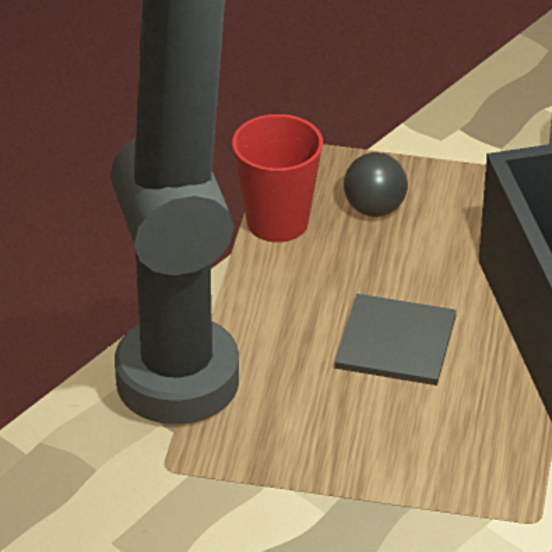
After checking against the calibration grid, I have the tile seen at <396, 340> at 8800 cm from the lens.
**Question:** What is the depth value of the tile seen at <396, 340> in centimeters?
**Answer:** Roughly 189 cm. The 8800 cm figure must have the wrong number or unit.

